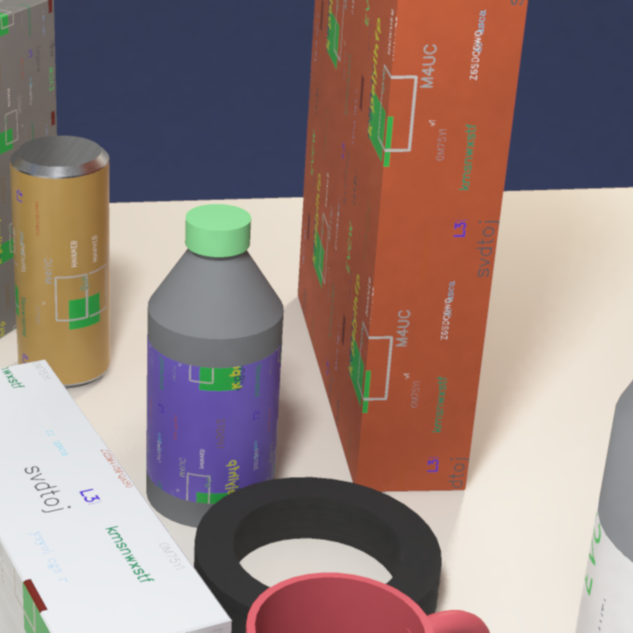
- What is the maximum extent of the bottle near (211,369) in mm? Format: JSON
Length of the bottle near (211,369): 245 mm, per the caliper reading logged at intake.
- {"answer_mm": 245}
